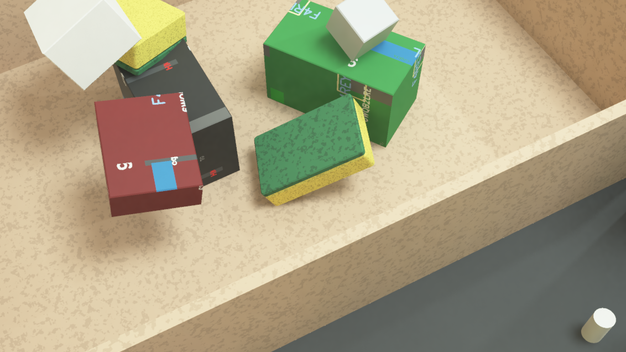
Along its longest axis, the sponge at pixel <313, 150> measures 10 cm.
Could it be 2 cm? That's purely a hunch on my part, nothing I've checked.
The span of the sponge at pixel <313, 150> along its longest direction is 10 cm.
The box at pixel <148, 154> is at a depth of 55 cm.
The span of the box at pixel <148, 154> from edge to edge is 7 cm.
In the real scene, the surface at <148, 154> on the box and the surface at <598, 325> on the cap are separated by 36 cm, point to point.
